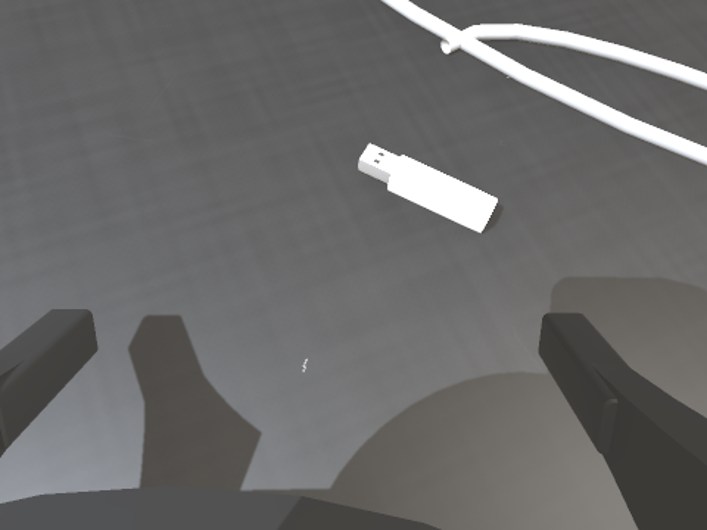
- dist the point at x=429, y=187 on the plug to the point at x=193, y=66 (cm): 10.2
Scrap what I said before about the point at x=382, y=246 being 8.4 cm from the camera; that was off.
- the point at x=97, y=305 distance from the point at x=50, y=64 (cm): 10
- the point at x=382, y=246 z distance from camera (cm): 18.8
